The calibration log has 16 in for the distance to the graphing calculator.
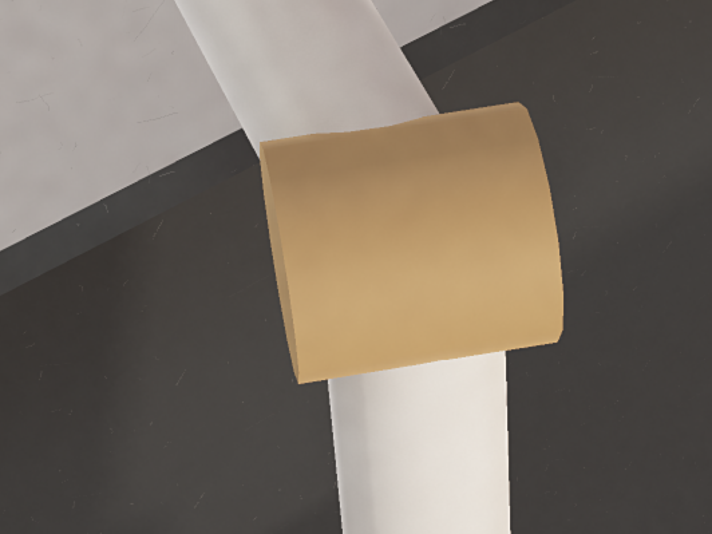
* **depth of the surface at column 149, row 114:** 100.9 in.
